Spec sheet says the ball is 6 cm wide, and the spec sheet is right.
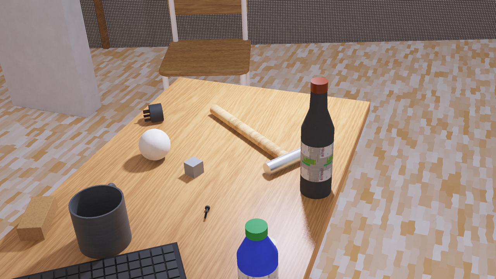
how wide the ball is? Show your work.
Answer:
Physical size ≈ 6.0 cm, as given
No estimate is needed, so the answer is 6.0 cm.
